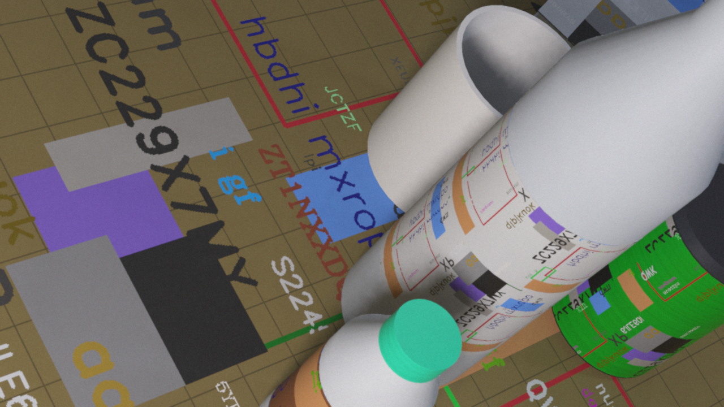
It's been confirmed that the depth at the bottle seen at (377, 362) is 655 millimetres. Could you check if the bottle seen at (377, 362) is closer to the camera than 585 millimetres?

no

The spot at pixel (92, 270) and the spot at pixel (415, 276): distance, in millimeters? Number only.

182

